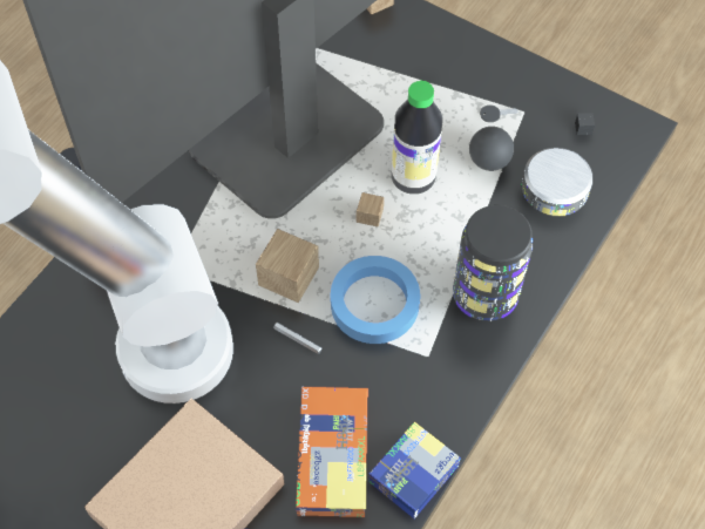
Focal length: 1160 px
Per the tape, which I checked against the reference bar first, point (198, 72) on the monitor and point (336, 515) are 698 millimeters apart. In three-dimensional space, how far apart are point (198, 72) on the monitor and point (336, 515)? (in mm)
698 millimeters
